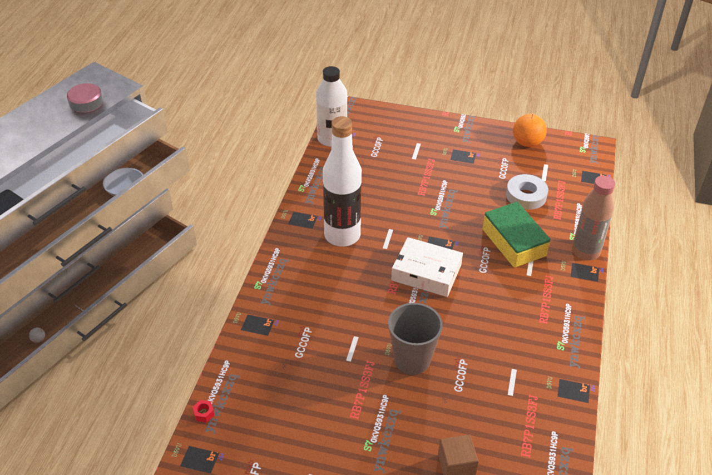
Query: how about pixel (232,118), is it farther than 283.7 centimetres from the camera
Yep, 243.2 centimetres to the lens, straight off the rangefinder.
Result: No.
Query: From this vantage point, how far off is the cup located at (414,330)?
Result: Roughly 101.8 centimetres.
